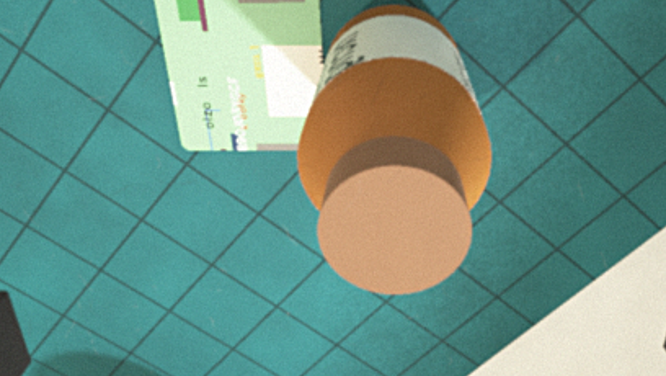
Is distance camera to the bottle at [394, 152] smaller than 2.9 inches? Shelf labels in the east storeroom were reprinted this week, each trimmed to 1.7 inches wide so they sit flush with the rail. nope
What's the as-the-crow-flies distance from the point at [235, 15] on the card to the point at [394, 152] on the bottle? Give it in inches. about 4.1 inches
